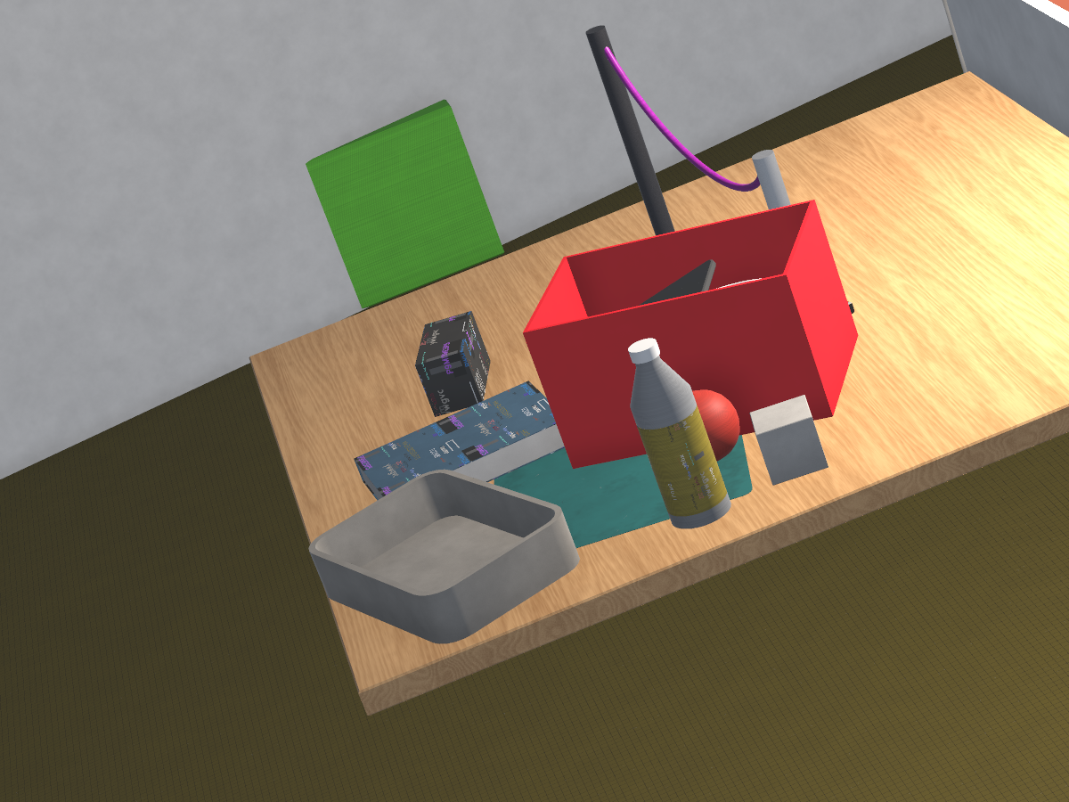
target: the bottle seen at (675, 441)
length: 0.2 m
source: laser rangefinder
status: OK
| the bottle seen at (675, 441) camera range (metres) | 2.92 |
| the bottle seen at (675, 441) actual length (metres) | 0.2 |
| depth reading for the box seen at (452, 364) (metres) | 3.42 |
